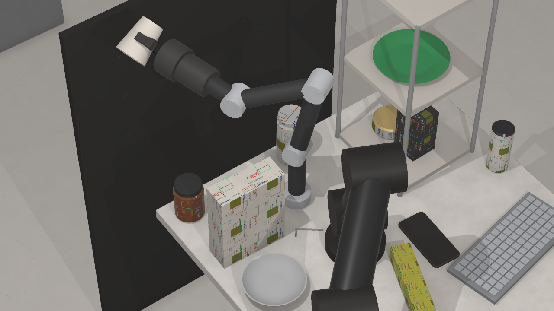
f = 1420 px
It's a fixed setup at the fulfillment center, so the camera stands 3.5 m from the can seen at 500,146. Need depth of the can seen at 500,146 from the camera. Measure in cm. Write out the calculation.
Distance ≈ 350.0 cm (as stated)
Answer: 350.0 cm
